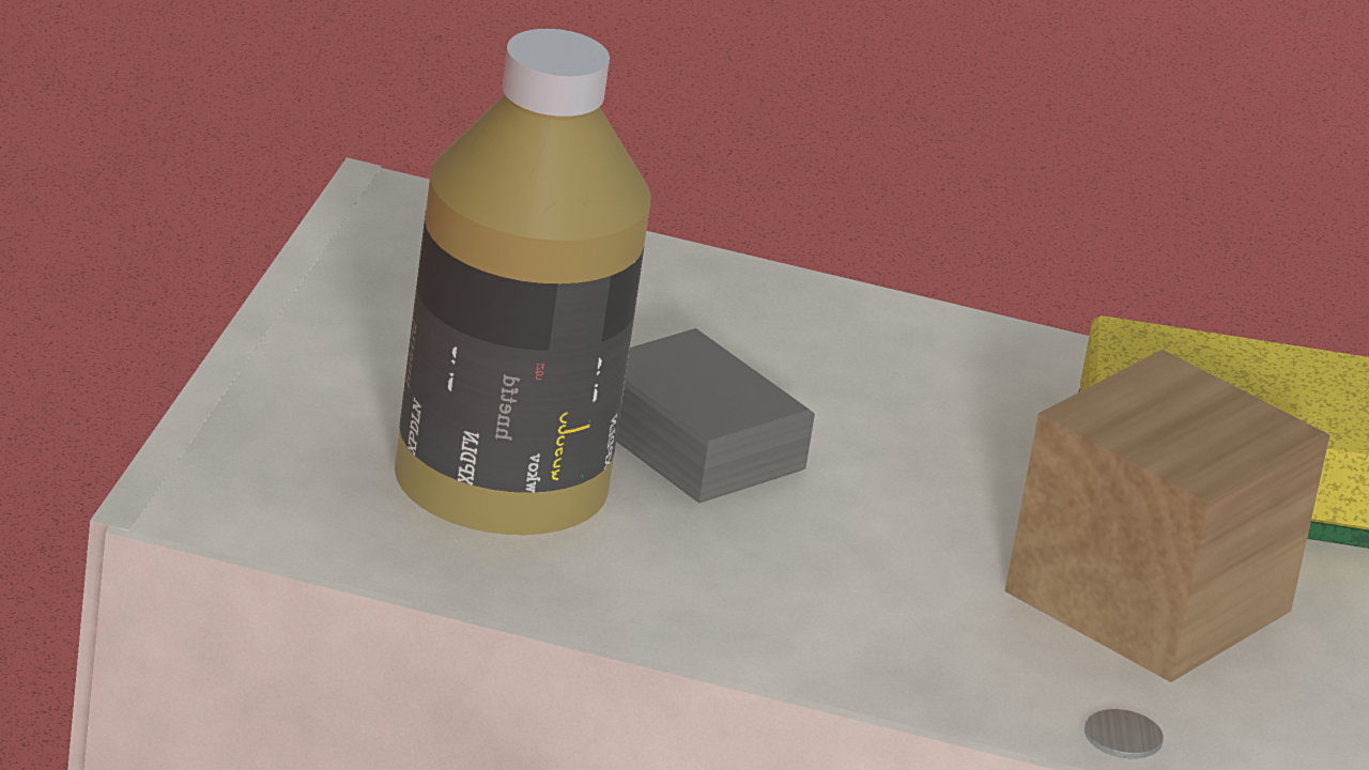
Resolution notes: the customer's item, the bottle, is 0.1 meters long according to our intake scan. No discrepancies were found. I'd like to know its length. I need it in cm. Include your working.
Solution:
Physical size ≈ 10.0 cm (from the question)
No estimate is needed, so the answer is 10.0 cm.
